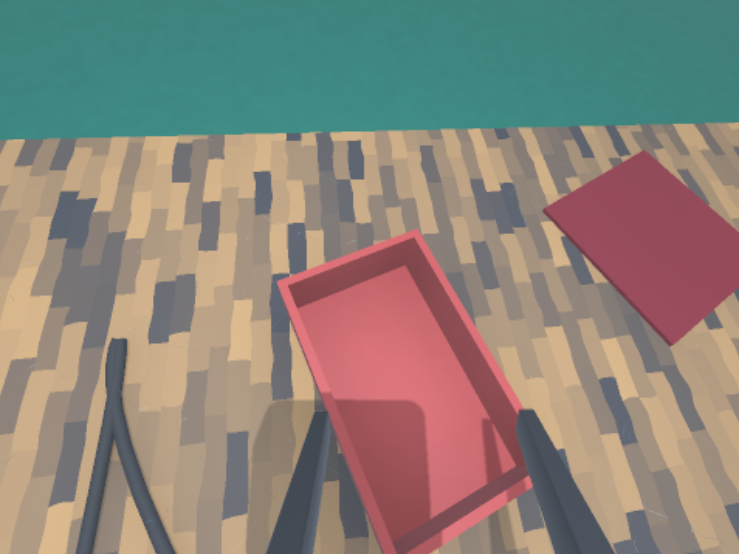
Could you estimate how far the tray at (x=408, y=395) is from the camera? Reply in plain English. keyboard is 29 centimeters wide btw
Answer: The camera sees the tray at (x=408, y=395) at a depth of 19.4 centimeters.
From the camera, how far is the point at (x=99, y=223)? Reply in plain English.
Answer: The depth of the point at (x=99, y=223) is 22.4 centimeters.
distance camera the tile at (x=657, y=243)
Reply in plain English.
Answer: The distance between the lens and the tile at (x=657, y=243) is 23.8 centimeters.
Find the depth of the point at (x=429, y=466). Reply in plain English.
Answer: The point at (x=429, y=466) is at a depth of 18.2 centimeters.
